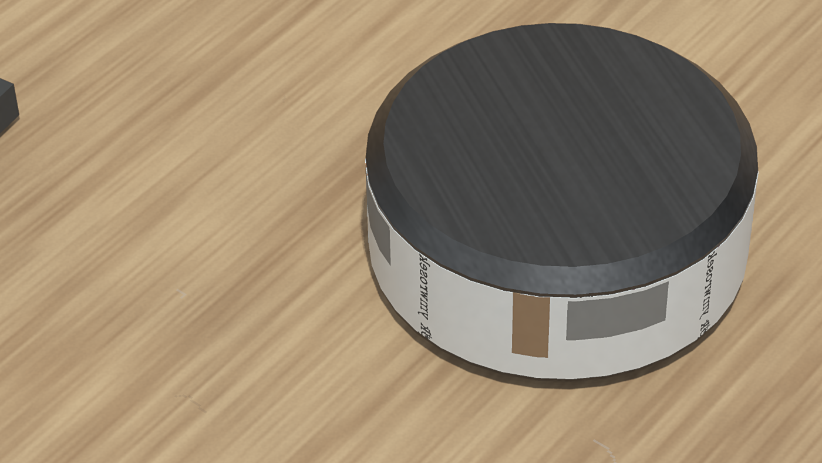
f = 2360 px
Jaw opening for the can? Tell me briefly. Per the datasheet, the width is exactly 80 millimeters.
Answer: 80 millimeters wide.
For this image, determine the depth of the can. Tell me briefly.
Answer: 482 millimeters.
